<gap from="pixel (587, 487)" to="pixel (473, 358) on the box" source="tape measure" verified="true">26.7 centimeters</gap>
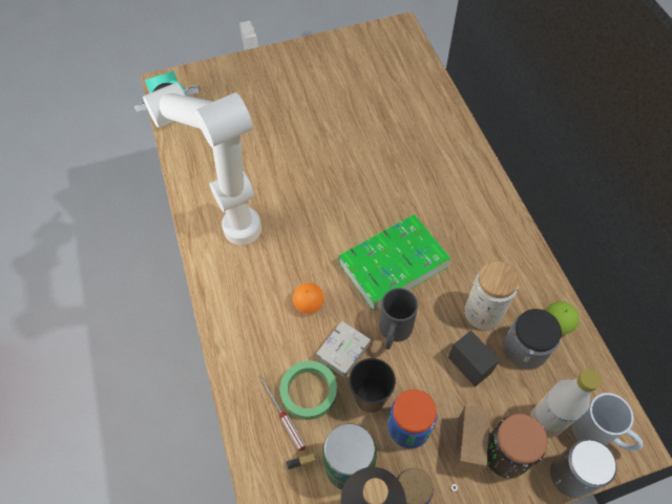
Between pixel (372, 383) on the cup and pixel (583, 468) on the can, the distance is 37.7 centimeters.
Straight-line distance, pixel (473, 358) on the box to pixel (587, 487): 26.7 centimeters.
